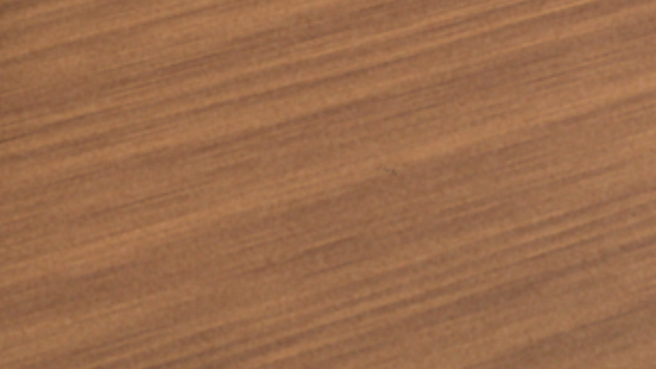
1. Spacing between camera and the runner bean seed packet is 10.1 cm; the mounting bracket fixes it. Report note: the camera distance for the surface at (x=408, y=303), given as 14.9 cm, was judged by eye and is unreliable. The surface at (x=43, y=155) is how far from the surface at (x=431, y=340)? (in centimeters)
7.9 cm.
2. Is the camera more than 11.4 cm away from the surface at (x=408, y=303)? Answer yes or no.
Yes.
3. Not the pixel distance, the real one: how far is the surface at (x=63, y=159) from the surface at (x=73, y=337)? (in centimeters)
3.7 cm.
